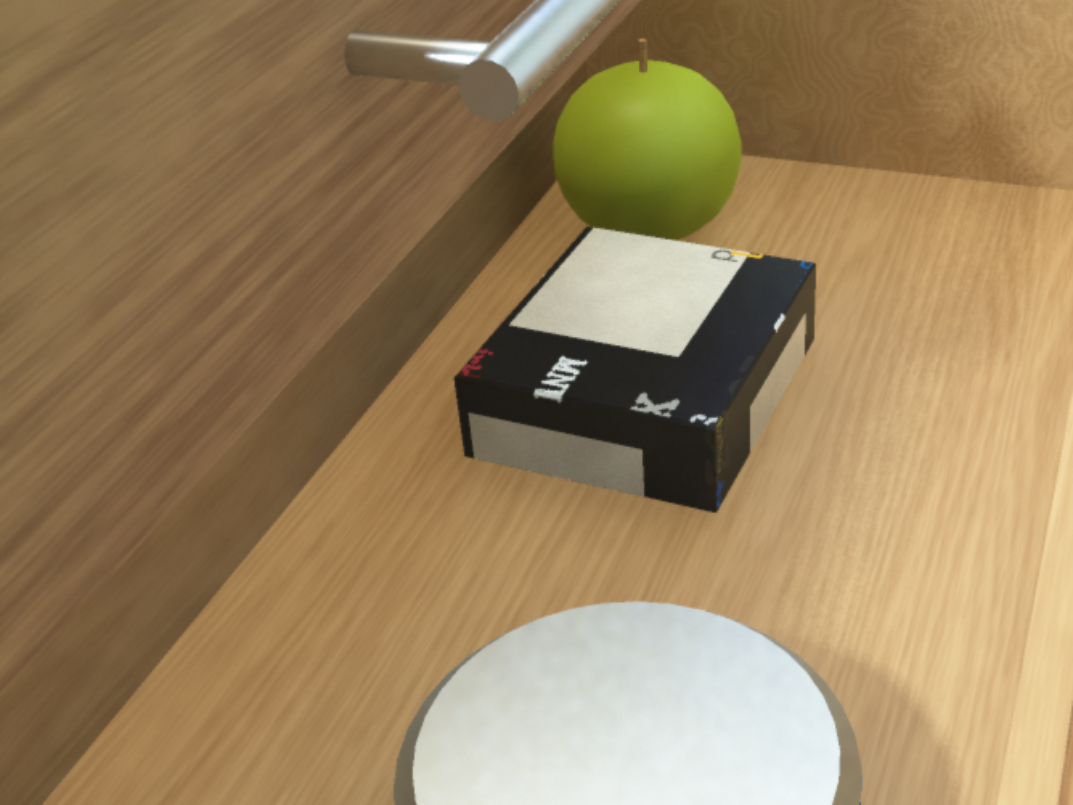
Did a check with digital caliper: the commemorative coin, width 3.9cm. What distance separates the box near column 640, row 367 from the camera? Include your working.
Actual size ≈ 8.0 cm
Endpoints: (497, 328), (782, 392)
Size in pixels = √((782 - 497)² + (392 - 328)²) = 292 px
Focal length ≈ 1490 px
Depth = focal length × actual size / size in pixels = 1490 × 8.0 / 292 = 40.8 cm
